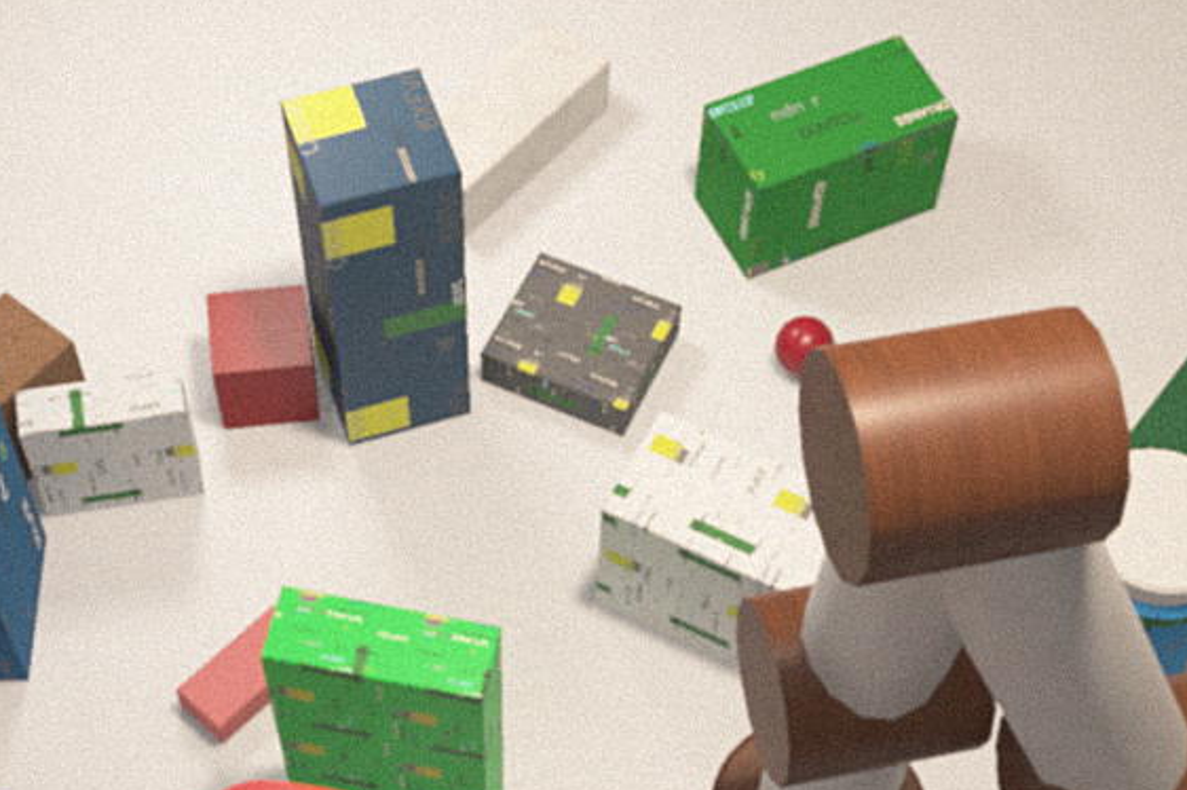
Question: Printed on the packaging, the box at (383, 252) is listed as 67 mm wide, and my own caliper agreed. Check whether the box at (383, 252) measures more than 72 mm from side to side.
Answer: No

